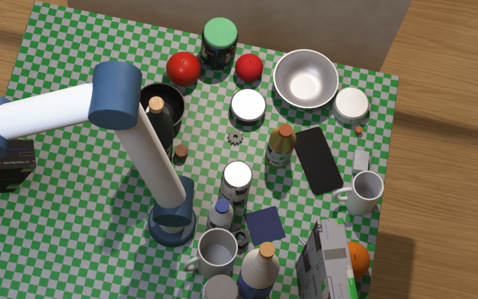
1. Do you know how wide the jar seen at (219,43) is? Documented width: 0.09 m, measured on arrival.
0.09 m
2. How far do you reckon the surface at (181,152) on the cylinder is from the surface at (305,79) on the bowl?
roughly 0.4 m
